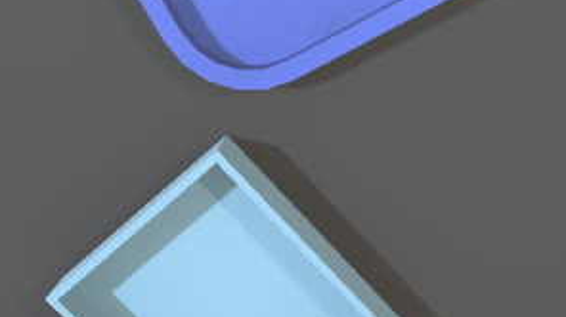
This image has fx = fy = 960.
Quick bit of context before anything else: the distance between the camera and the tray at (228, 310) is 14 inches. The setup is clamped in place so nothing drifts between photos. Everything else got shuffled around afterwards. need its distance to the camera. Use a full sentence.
The z-distance from the camera to the tray at (228, 310) is 14 inches.
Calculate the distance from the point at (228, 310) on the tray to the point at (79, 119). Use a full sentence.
The distance from the point at (228, 310) on the tray to the point at (79, 119) is 3.4 inches.
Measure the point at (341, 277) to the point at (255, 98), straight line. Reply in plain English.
Straight-line distance, the point at (341, 277) to the point at (255, 98): 2.7 inches.
